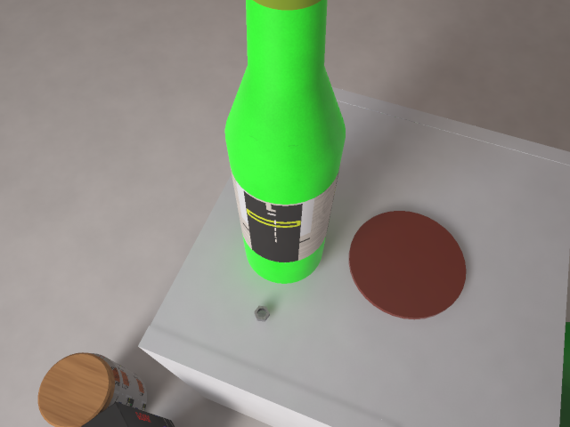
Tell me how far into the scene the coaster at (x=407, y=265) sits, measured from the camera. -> about 32.3 cm
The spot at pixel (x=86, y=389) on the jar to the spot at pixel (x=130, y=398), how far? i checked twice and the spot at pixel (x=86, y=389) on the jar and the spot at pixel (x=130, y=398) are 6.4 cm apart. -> 6.4 cm
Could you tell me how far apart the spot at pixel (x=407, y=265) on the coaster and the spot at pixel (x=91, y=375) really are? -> about 33.4 cm
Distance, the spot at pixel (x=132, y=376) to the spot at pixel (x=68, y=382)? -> about 8.7 cm
